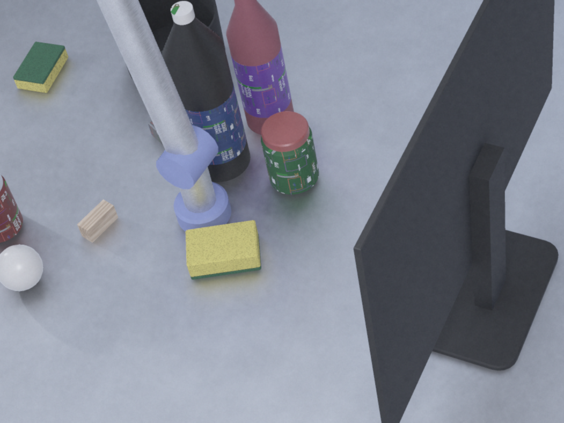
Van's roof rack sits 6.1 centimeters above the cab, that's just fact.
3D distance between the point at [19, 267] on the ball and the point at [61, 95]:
40 centimeters
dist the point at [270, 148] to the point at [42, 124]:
44 centimeters
